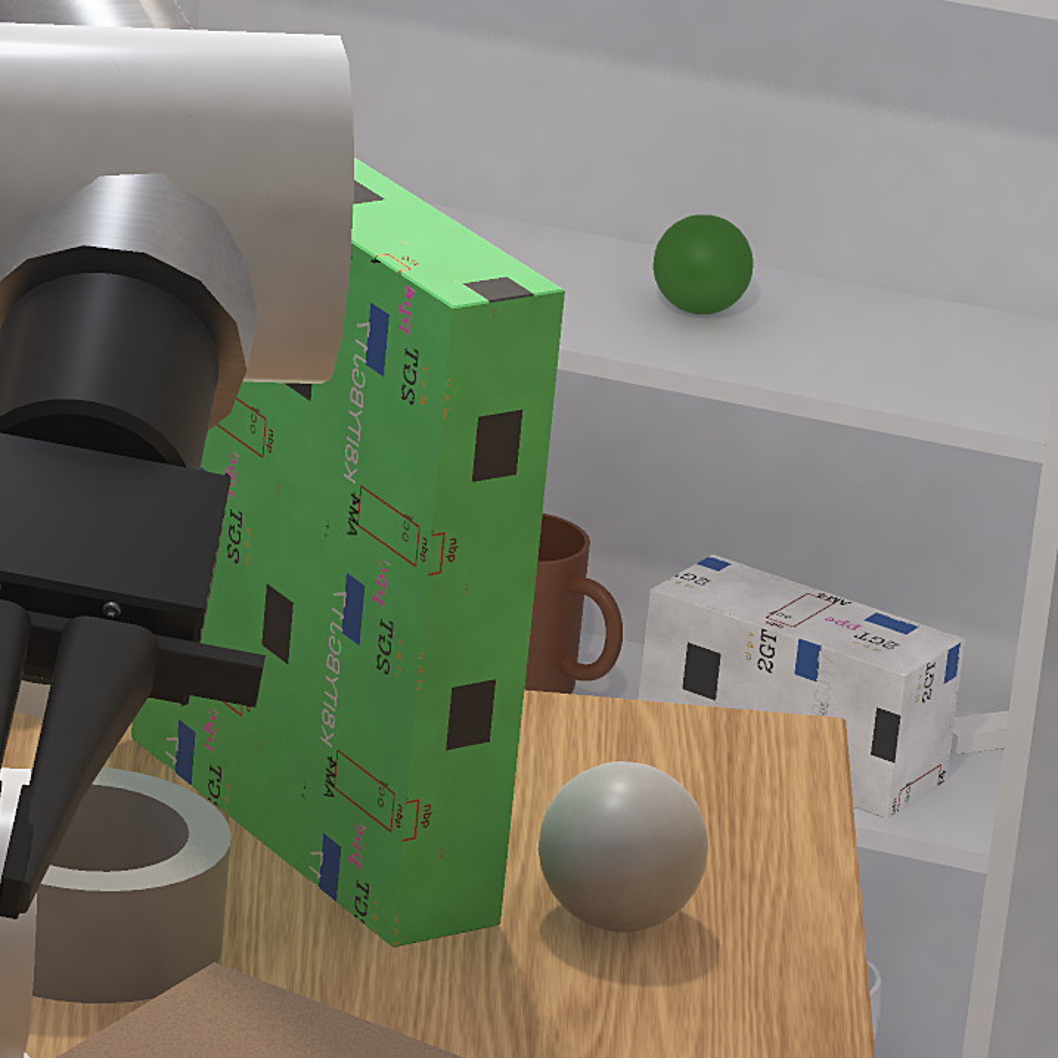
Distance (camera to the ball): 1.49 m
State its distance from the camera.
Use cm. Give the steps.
Depth ≈ 149.0 cm (given)
Answer: 149.0 cm
